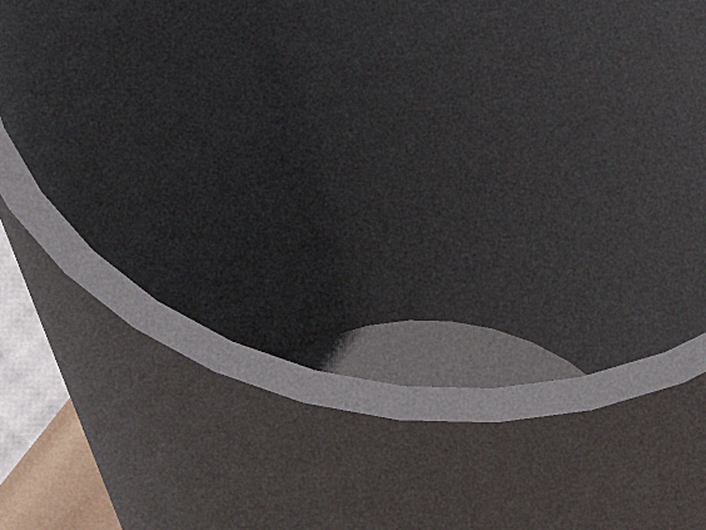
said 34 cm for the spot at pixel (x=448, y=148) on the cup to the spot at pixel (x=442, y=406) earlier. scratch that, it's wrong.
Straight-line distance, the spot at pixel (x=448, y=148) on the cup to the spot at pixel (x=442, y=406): 10 cm.
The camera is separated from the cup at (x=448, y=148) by 38 cm.
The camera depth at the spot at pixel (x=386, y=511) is 29 cm.
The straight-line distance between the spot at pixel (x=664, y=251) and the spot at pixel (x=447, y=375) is 4 cm.
